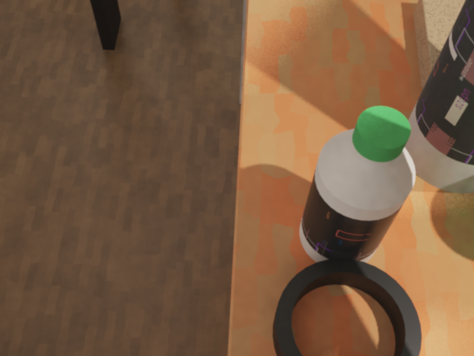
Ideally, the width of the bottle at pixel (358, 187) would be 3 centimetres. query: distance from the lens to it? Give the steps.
True size: about 5.7 cm
Edge pixels: (314, 173), (405, 199)
Size in pixels = sqrt((405 - 314)^2 + (199 - 173)^2) = 95 px
Focal length: about 540 px
Depth = focal length * true size / size in pixels = 540 * 5.7 / 95 = 32.4 cm
